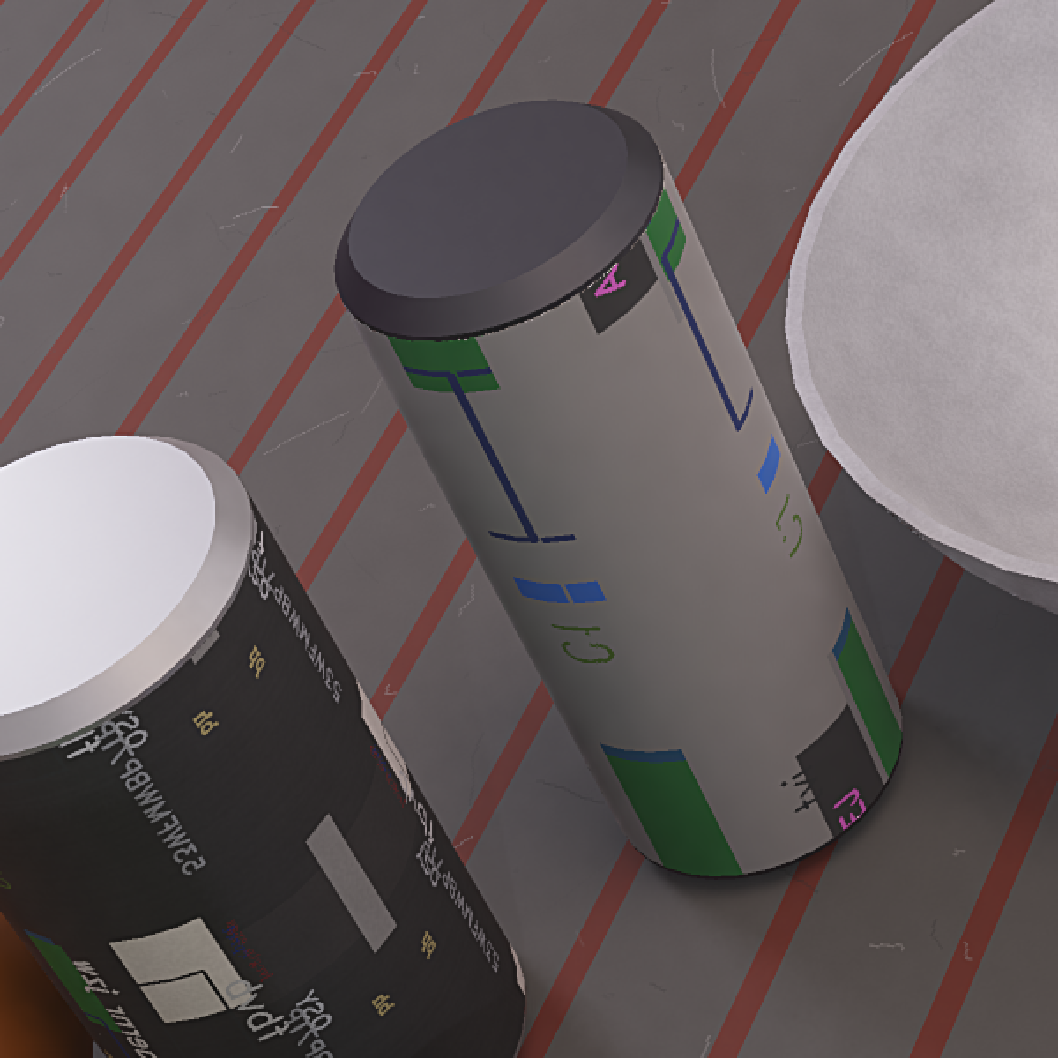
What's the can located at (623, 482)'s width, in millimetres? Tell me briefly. For the can located at (623, 482), the width is 52 mm.
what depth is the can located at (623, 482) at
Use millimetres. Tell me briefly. The z-distance from the camera to the can located at (623, 482) is 518 mm.
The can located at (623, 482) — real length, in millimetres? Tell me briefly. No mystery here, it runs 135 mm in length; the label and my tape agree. The overall length of the can located at (623, 482) works out to 135 mm.
